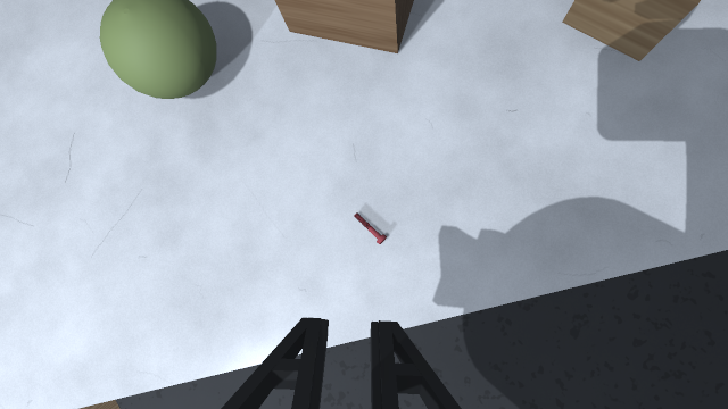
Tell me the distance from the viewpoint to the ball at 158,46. The camera is 7.8 inches from the ball at 158,46.
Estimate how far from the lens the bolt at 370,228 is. That's 8.4 inches.
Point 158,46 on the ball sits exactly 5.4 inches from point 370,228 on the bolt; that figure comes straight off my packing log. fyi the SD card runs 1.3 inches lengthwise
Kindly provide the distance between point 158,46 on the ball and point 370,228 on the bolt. No need to estimate: it's 5.4 inches.
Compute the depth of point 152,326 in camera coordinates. It's 8.7 inches away.
